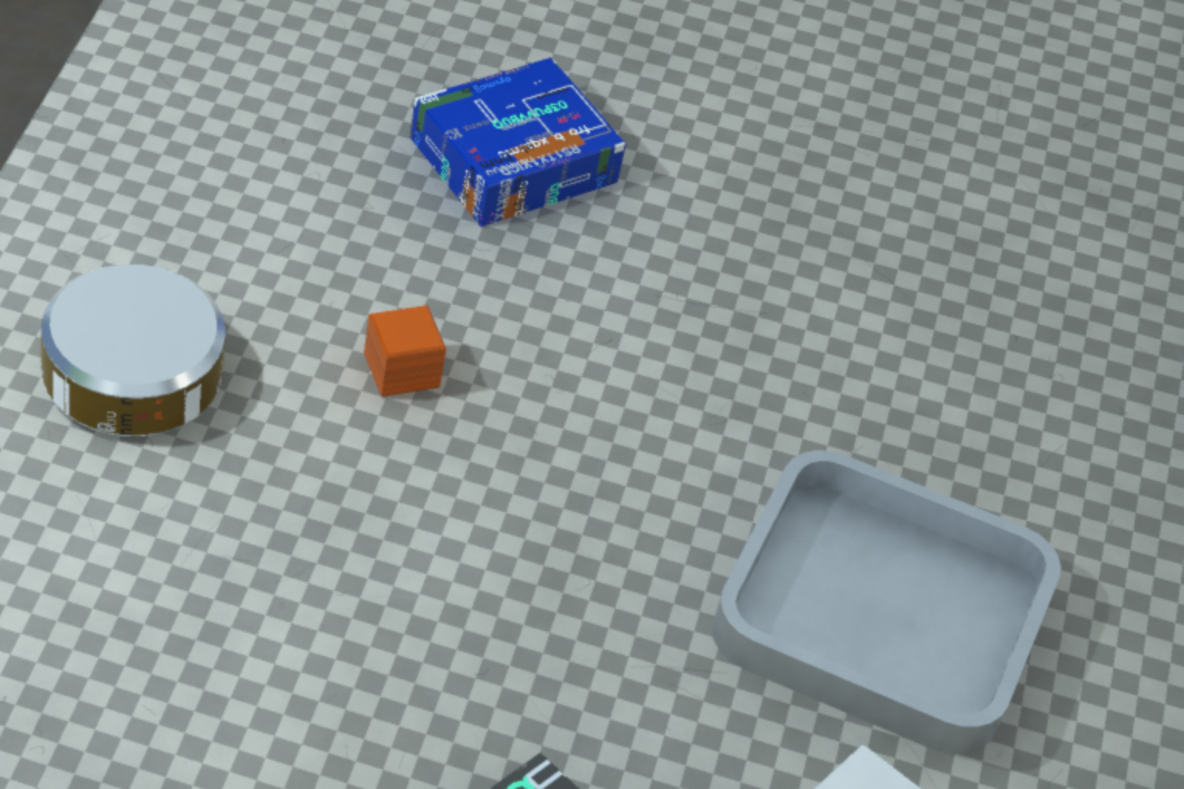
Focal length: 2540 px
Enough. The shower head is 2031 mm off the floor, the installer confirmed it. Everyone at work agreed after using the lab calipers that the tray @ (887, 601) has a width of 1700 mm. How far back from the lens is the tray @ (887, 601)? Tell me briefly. It's roughly 1134 mm from the lens.
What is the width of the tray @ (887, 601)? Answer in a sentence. Roughly 128 mm. The 1700 mm figure must have the wrong number or unit.
